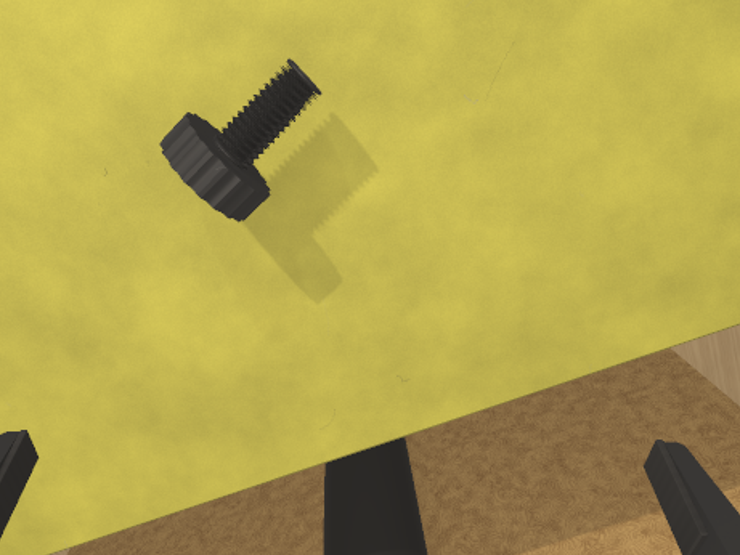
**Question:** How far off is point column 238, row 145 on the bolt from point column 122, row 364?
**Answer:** 13.9 centimetres

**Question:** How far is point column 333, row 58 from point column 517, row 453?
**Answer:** 54.2 centimetres

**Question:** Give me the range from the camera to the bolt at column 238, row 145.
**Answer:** 26.7 centimetres

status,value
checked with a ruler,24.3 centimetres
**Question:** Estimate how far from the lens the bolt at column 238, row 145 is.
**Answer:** 24.3 centimetres

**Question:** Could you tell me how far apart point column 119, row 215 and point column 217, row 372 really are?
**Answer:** 8.5 centimetres

